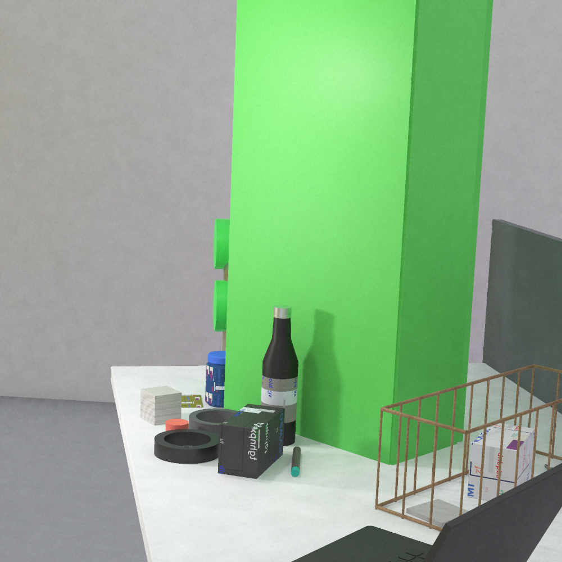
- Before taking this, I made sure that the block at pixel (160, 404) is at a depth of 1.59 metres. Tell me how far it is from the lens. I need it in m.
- It's 1.59 metres.
